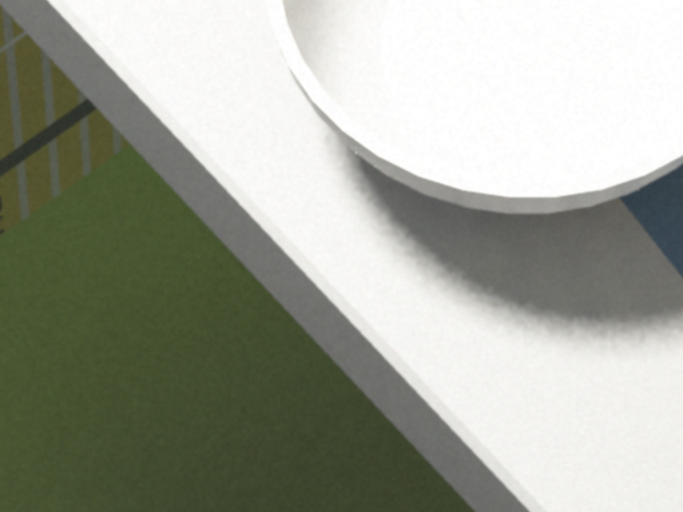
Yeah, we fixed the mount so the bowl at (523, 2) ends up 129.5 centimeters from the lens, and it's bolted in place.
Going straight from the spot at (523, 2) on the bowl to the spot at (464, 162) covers 5.8 centimeters.
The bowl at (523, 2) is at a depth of 129.5 centimeters.
